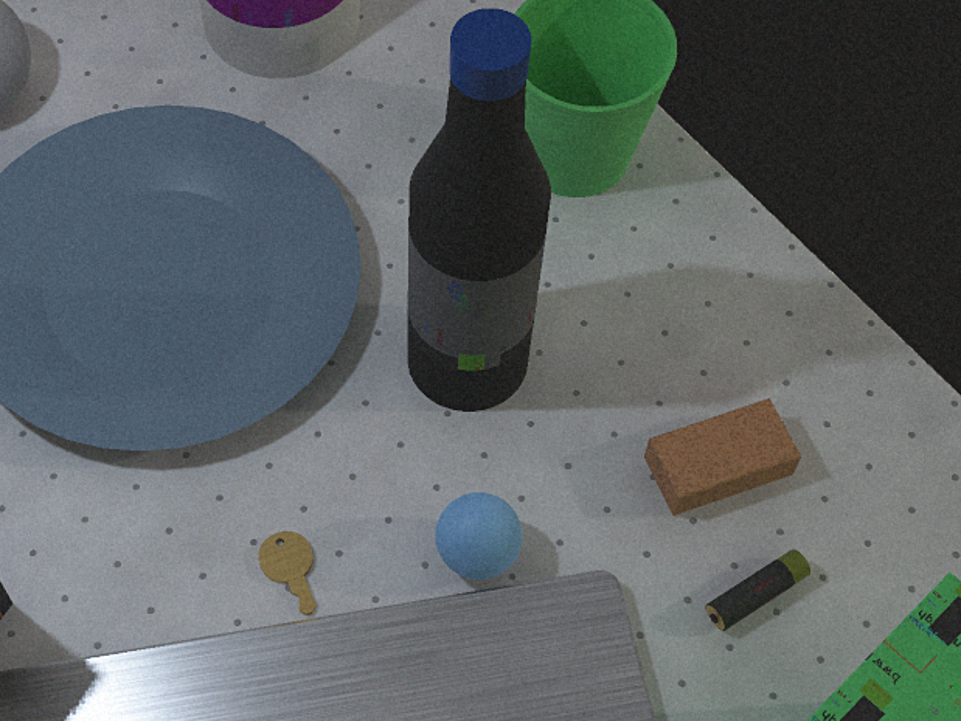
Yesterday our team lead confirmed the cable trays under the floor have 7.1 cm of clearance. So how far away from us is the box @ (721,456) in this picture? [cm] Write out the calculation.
Real span ≈ 6.5 cm
Endpoints: (656, 478), (787, 434)
Span in the image = √((787 − 656)² + (478 − 434)²) = 138 px
Focal length ≈ 1610 px
Depth = focal length × real span ÷ span in the image = 1610 × 6.5 ÷ 138 = 75.8 cm
